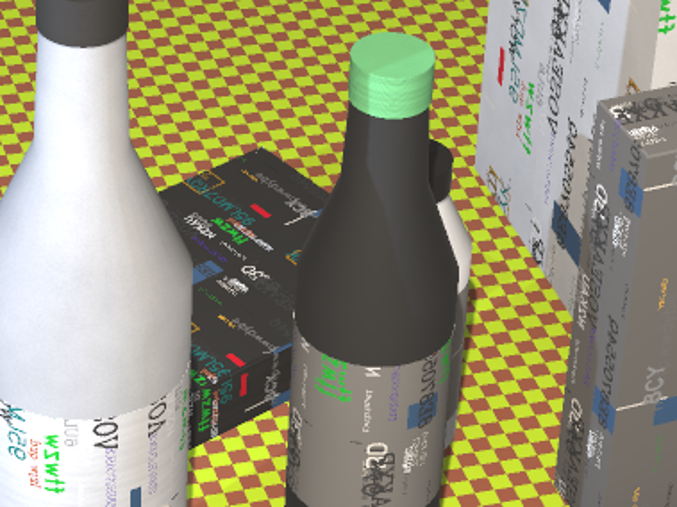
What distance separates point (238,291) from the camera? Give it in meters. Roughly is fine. 1.35 m
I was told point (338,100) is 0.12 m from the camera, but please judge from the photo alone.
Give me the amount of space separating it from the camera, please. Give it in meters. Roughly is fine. 1.52 m
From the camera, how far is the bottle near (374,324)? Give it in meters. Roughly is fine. 1.16 m
